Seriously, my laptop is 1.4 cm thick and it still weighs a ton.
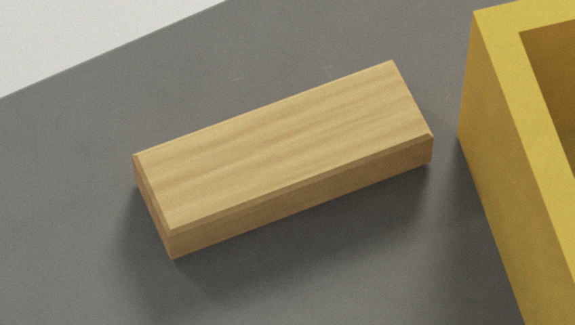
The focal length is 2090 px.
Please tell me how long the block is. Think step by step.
Depth ≈ 68.0 cm
Edge pixels: (148, 208), (417, 107)
Apparent size = sqrt((417 - 148)^2 + (208 - 107)^2) = 287 px
True size = depth * apparent size / focal length = 68.0 * 287 / 2090 = 9.3 cm
